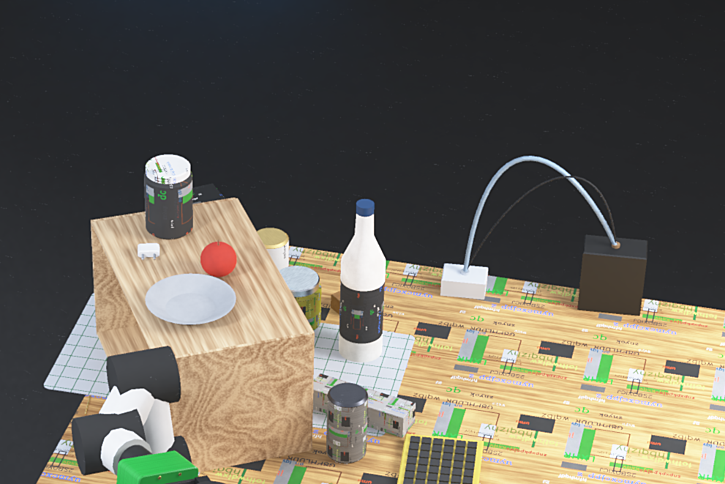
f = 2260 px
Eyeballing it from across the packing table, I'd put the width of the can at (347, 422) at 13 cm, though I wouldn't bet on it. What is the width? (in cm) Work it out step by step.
Depth ≈ 365.6 cm
Edges: (327, 422), (367, 423)
Size in the image = √((367 - 327)² + (423 - 422)²) = 40 px
Real size = depth × size in the image / focal length = 365.6 × 40 / 2260 = 6.5 cm
